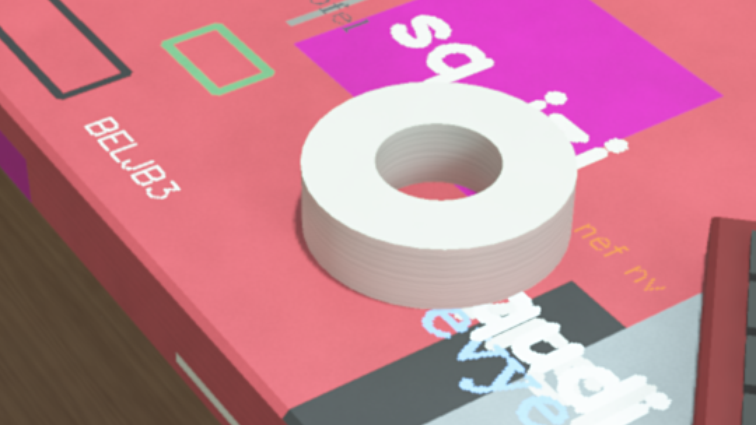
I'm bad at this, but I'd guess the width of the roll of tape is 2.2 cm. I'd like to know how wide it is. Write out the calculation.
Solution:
Distance from the camera ≈ 46.9 cm
Edges: (301, 196), (574, 196)
Apparent span = 574 - 301 = 273 px
Focal length ≈ 1930 px
Real span = distance from the camera · apparent span / focal length = 46.9 · 273 / 1930 = 6.6 cm
